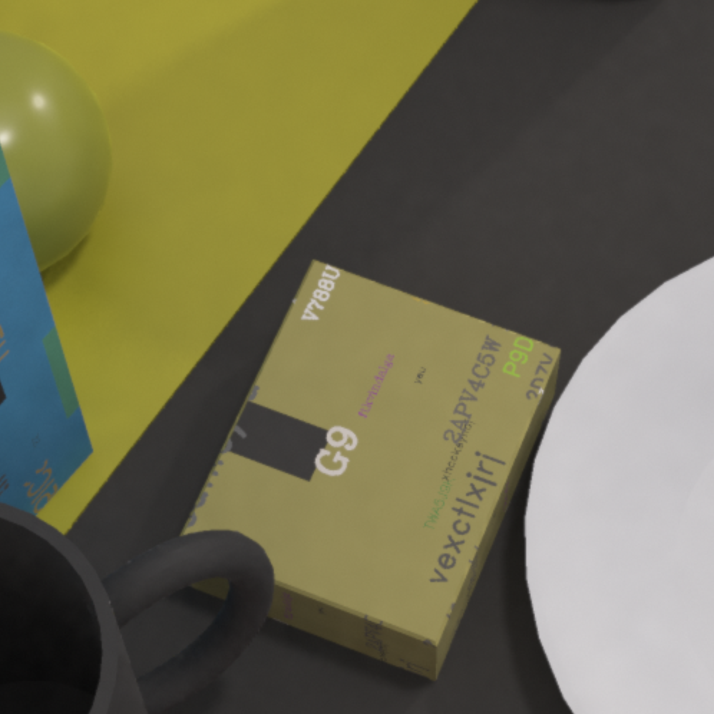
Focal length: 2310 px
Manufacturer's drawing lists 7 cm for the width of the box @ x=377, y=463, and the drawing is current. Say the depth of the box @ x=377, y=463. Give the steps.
Real span ≈ 7.0 cm (as stated)
Edges: (241, 411), (501, 518)
Span in the image = √((501 - 241)² + (518 - 411)²) = 281 px
Distance from the camera = focal length · real span / span in the image = 2310 · 7.0 / 281 = 57.5 cm
